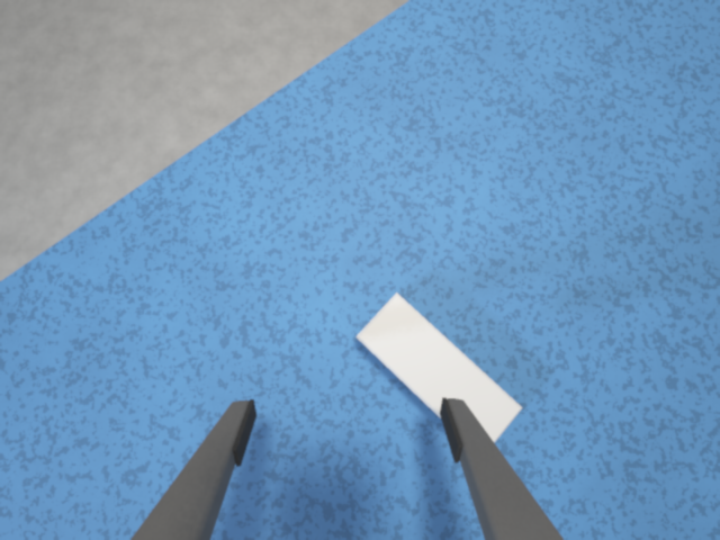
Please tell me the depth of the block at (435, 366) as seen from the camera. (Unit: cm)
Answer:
15.6 cm
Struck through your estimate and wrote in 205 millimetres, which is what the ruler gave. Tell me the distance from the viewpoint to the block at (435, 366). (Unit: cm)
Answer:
20.5 cm
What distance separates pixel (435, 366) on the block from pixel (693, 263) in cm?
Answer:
21.6 cm
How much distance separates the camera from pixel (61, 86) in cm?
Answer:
115.8 cm
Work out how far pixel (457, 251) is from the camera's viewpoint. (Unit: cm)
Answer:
23.9 cm
